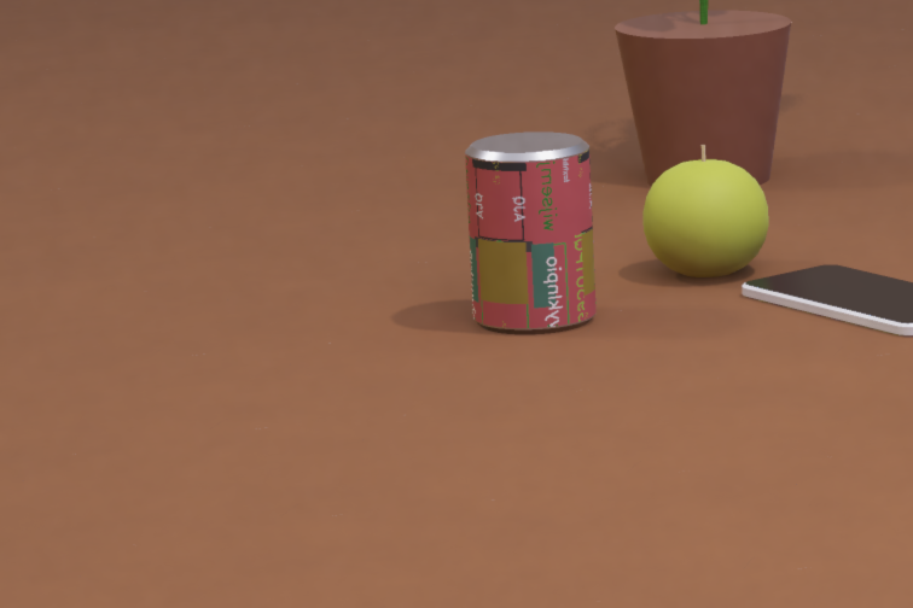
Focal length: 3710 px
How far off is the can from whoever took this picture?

2.19 m

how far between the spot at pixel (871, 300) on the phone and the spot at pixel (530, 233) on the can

0.21 m

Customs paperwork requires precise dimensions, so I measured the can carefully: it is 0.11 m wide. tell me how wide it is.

0.11 m

